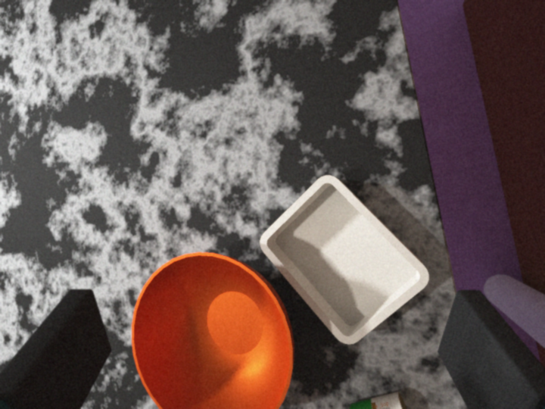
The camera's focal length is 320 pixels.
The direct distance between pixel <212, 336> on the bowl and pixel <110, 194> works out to 239 mm.
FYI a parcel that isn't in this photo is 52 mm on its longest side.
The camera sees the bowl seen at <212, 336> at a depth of 386 mm.
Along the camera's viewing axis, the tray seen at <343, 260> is 338 mm out.
